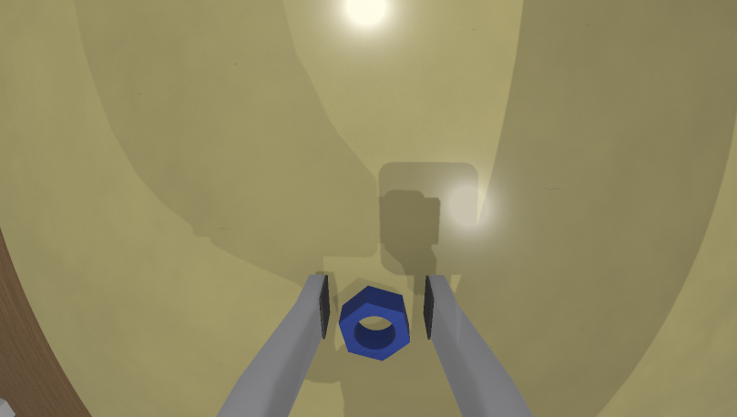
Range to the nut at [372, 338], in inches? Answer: 7.6 inches.
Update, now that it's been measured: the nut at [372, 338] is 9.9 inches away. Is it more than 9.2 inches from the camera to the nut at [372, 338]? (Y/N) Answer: Y.
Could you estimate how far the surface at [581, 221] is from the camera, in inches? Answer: 9 inches.
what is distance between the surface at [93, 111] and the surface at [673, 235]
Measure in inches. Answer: 17.4 inches.
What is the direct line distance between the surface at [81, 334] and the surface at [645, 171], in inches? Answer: 19.8 inches.
